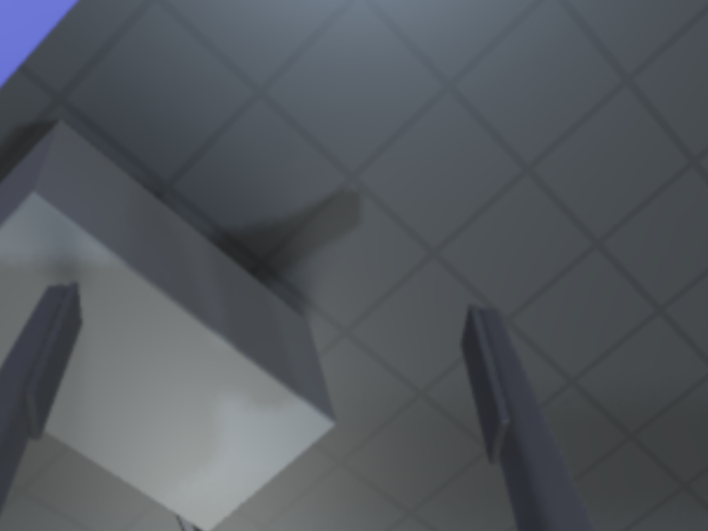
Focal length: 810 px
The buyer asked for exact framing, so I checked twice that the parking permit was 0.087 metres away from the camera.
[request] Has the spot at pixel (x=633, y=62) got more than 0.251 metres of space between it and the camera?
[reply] No
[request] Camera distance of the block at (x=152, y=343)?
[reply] 0.175 metres
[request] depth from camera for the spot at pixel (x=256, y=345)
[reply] 0.19 metres
